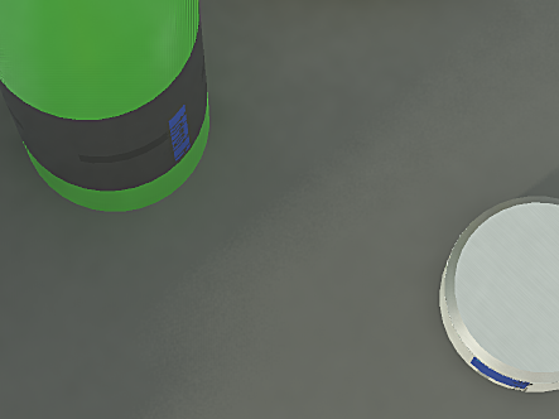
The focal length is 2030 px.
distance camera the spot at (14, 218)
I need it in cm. 94.7
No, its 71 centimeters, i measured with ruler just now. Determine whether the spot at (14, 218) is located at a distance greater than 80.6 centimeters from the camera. no
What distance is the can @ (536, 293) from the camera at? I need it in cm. 67.8
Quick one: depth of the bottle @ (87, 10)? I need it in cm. 52.9
